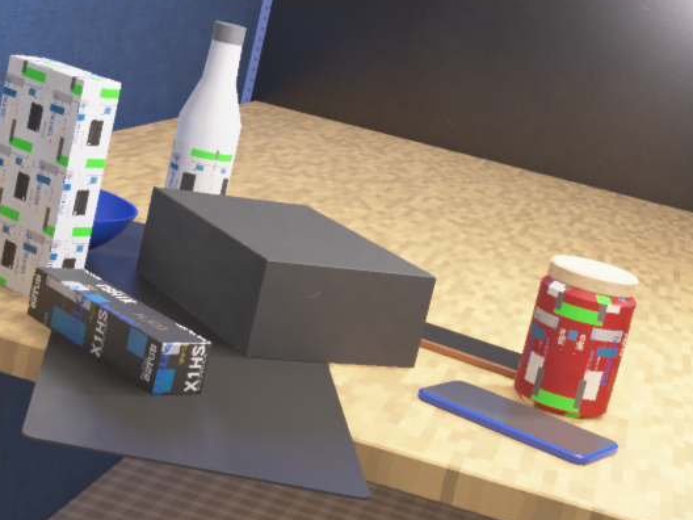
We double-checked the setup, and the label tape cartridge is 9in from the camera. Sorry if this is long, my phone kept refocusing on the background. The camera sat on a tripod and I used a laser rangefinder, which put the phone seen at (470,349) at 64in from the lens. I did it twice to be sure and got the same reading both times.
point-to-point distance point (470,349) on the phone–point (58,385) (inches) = 21
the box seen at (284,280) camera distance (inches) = 56
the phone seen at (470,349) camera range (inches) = 64
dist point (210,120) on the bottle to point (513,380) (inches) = 17
